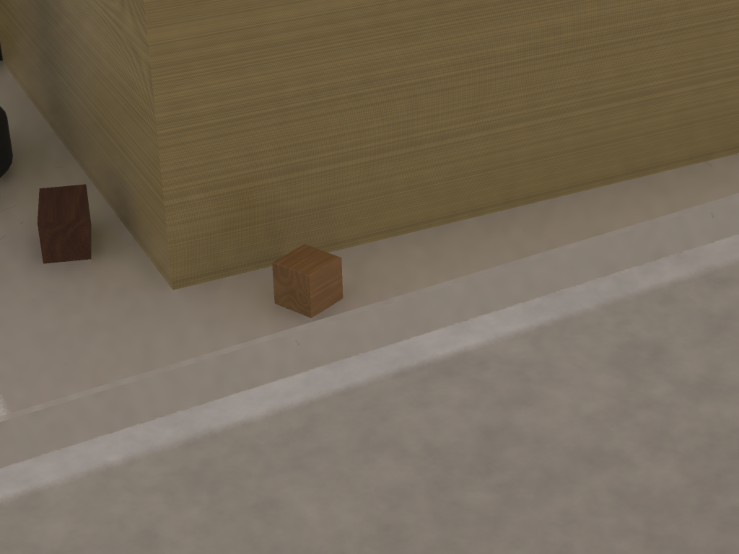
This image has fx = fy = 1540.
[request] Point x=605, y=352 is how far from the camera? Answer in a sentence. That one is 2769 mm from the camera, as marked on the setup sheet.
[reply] The depth of point x=605, y=352 is 2769 mm.
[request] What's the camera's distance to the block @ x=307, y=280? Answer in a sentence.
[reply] The camera sees the block @ x=307, y=280 at a depth of 1155 mm.
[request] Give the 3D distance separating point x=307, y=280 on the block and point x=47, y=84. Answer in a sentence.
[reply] The straight-line distance between point x=307, y=280 on the block and point x=47, y=84 is 450 mm.
